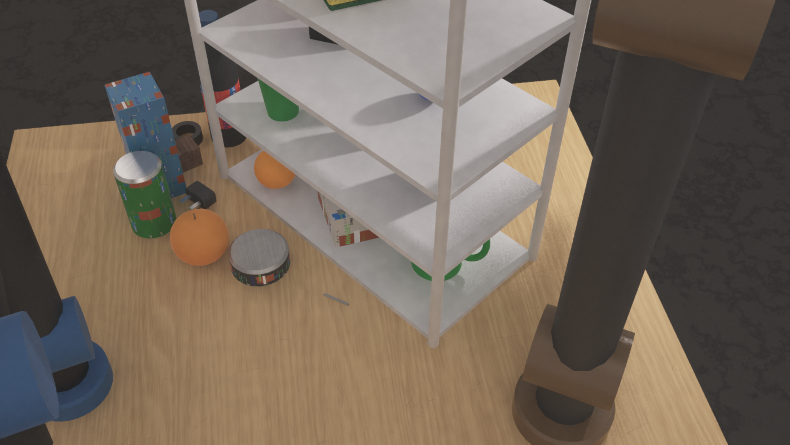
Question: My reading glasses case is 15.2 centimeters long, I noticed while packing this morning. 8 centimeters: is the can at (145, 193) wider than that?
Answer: no

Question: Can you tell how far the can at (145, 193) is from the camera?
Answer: 114.4 centimeters

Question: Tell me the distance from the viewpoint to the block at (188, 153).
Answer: 129.1 centimeters

